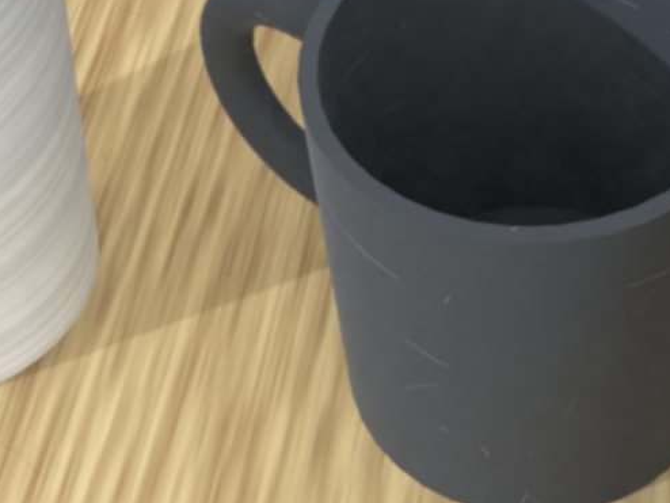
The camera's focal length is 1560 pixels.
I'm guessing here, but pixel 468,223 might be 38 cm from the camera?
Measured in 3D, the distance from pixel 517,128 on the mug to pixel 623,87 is 2.5 cm.
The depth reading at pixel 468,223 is 21.4 cm.
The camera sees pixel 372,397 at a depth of 27.1 cm.
